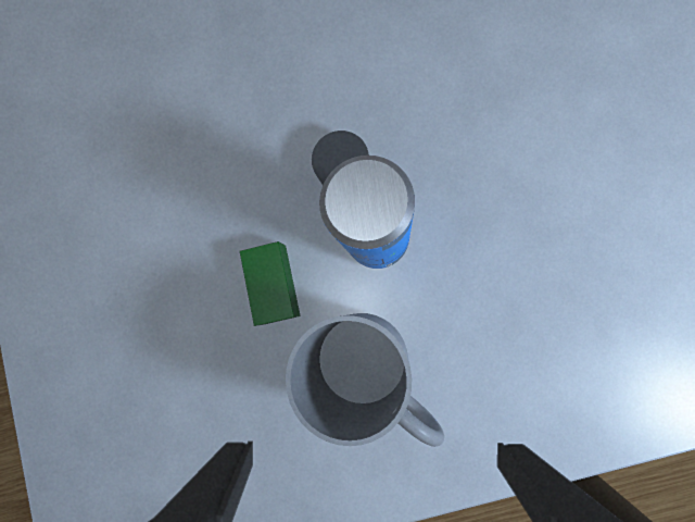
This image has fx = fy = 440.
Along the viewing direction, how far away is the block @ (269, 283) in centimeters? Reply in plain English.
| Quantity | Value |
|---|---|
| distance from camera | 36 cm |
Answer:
Seen from the camera, the block @ (269, 283) lies at a depth of 36 cm.
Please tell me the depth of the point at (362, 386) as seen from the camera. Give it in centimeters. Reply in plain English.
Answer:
The z-distance from the camera to the point at (362, 386) is 36.3 cm.
